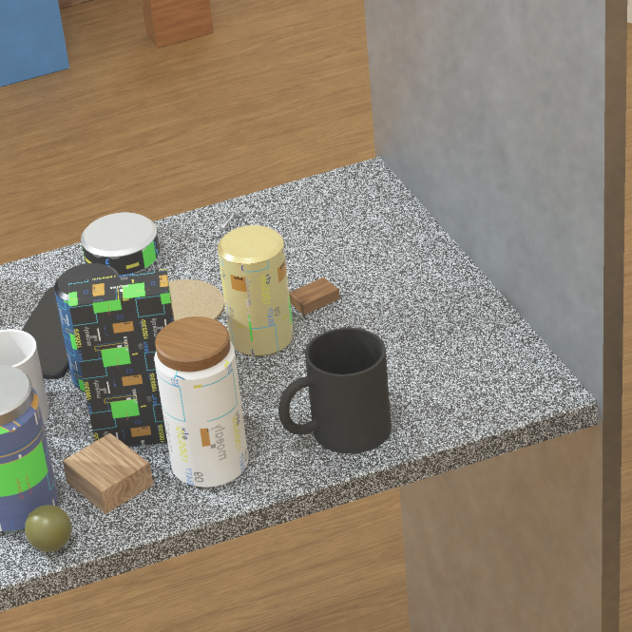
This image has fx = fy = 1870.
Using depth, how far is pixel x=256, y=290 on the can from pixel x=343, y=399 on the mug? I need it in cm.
18 centimetres

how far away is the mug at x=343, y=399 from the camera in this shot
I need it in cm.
172 centimetres

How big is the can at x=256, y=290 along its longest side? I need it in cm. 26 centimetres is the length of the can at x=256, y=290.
26 centimetres

